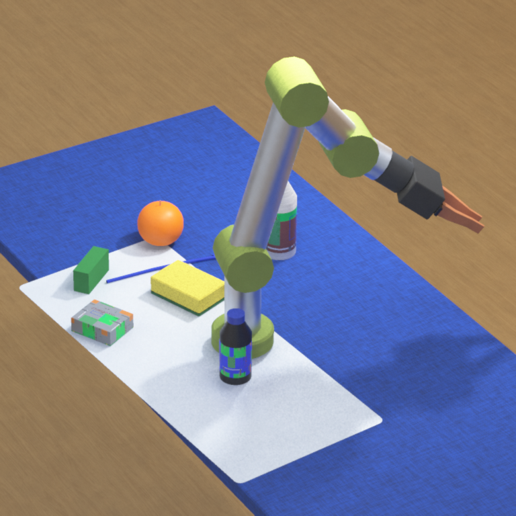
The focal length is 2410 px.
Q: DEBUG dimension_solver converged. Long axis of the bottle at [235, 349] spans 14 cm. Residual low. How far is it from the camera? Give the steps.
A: Actual size = 14.0 cm (given)
Endpoints: (235, 308), (235, 384)
Size in pixels = 384 - 308 = 76 px
Depth = focal length × actual size / size in pixels = 2410 × 14.0 / 76 = 443.9 cm
